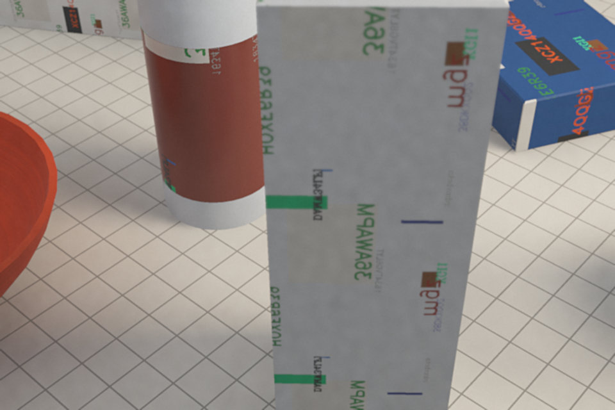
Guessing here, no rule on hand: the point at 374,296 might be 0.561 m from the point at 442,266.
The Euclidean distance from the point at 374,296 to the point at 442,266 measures 0.017 m.
